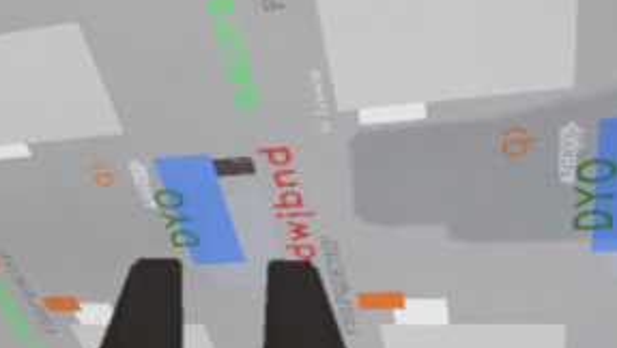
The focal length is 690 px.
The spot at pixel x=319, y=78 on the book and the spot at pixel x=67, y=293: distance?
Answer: Looks like 3.5 inches.
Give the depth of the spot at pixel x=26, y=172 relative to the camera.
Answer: The camera is 5.6 inches from the spot at pixel x=26, y=172.
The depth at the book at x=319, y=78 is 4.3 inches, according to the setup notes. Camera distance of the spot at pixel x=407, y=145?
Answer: The camera is 4.5 inches from the spot at pixel x=407, y=145.
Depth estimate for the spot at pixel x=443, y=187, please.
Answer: The camera is 4.7 inches from the spot at pixel x=443, y=187.
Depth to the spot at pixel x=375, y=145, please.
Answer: Depth: 4.5 inches.
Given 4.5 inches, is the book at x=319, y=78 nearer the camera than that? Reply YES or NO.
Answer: YES.
